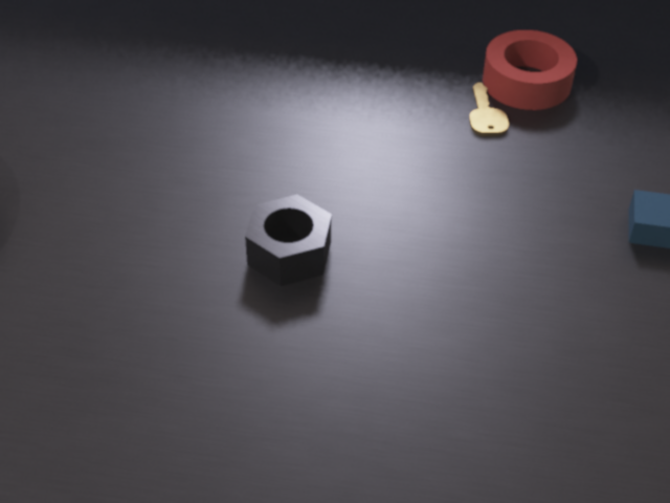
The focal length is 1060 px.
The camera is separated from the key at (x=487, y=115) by 603mm.
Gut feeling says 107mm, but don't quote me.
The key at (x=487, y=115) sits 603mm from the camera.
